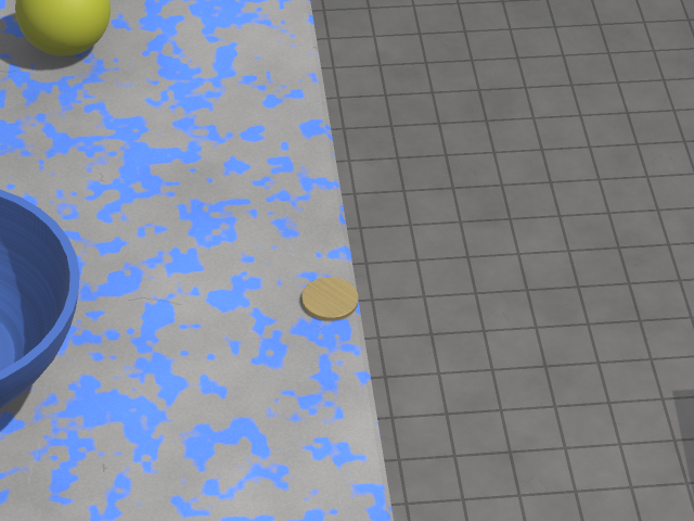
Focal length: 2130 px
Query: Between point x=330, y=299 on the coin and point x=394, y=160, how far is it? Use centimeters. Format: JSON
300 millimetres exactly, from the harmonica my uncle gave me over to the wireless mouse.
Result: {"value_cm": 129.8}
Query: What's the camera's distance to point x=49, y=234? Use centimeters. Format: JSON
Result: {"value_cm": 68.6}
